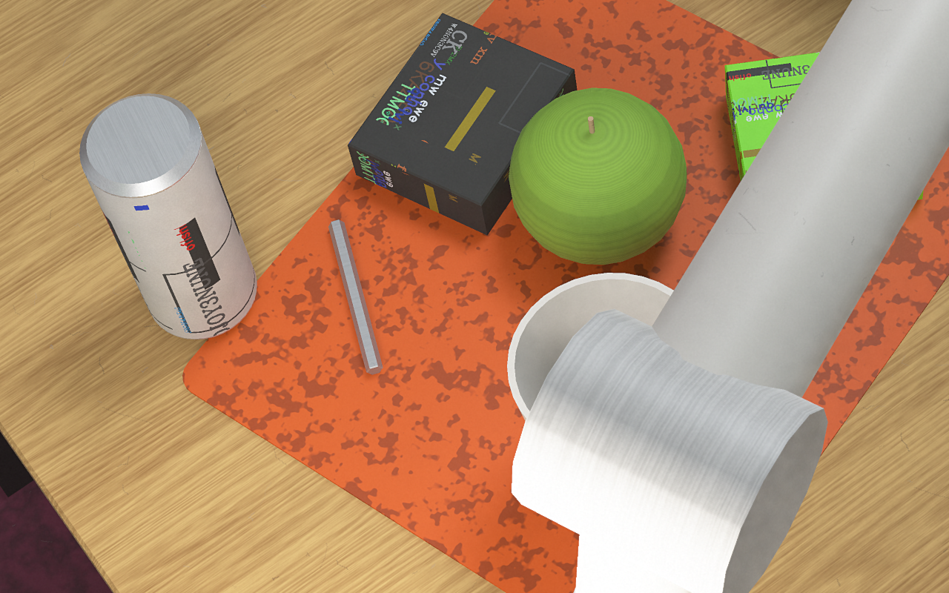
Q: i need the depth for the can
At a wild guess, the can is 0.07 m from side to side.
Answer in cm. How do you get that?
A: True size ≈ 5.2 cm
Edges: (115, 237), (225, 195)
Size in the image = √((225 − 115)² + (237 − 195)²) = 118 px
Focal length ≈ 2370 px
Depth = focal length × true size ÷ size in the image = 2370 × 5.2 ÷ 118 = 104.4 cm
